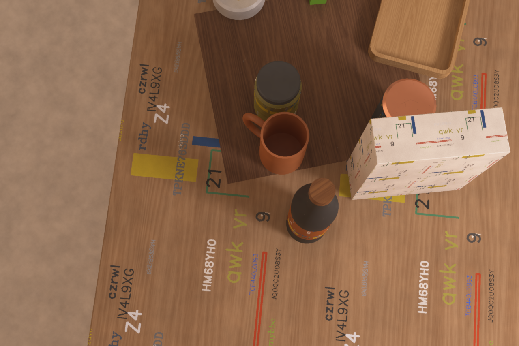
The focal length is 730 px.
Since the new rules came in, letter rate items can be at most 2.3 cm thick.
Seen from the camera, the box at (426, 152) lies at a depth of 86 cm.
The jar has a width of 6 cm.
